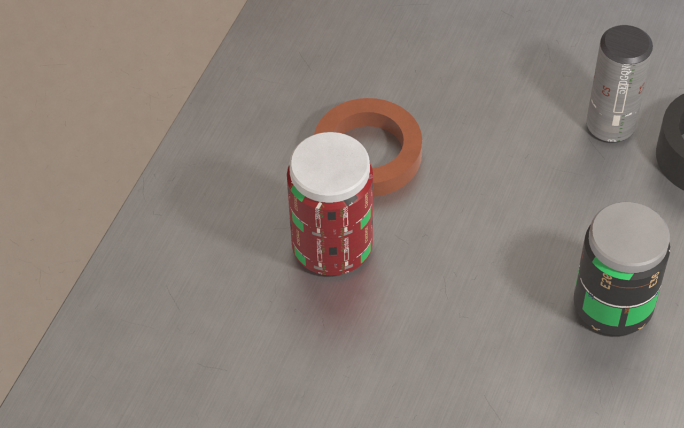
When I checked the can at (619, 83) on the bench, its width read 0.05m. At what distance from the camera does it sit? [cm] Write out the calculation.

Real span = 5.0 cm (your figure)
Opposite edges: (593, 79), (644, 88)
Span in pixels = sqrt((644 - 593)**2 + (88 - 79)**2) = 52 px
Focal length ~ 1550 px
Depth = focal length * real span / span in pixels = 1550 * 5.0 / 52 = 149.0 cm
